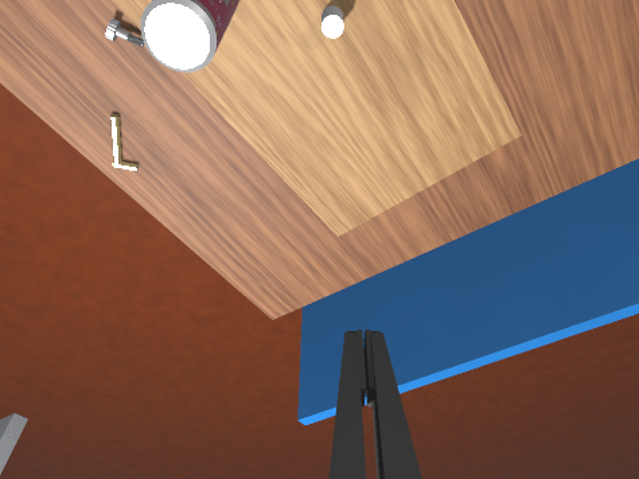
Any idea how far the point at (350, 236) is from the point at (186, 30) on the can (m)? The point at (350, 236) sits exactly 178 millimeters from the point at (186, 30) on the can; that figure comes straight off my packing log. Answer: 0.178
